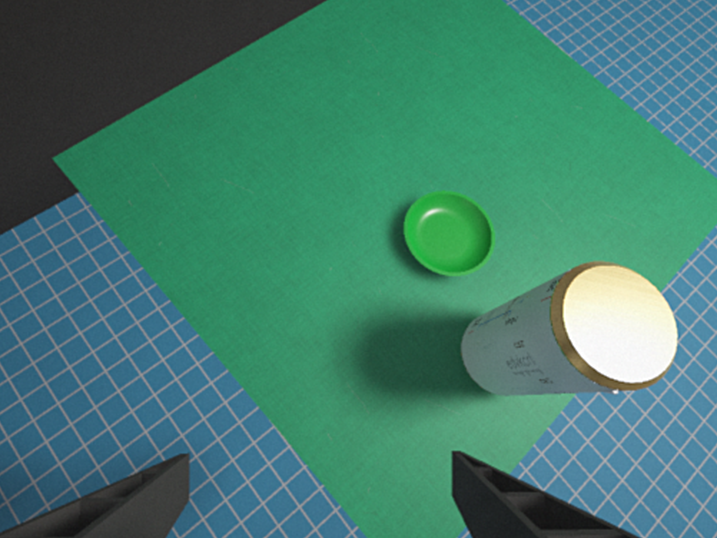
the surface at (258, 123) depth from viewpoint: 34.7 centimetres.
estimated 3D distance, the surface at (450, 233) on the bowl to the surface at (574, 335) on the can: 16.1 centimetres.
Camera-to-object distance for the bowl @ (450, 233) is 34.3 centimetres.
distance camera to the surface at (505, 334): 23.9 centimetres.
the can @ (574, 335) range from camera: 19 centimetres.
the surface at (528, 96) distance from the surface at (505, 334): 29.7 centimetres.
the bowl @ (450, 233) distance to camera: 34.3 centimetres.
